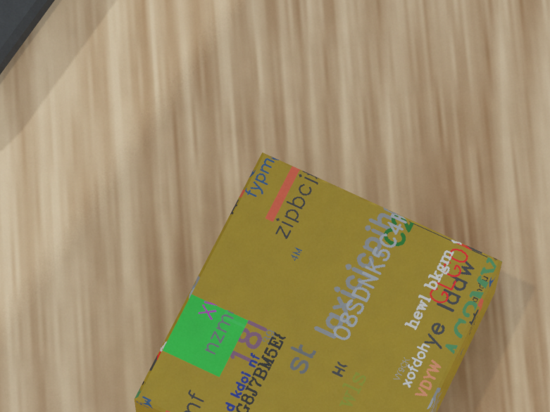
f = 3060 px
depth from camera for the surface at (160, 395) 80.1 cm
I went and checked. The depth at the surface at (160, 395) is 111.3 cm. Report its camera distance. 111.3 cm
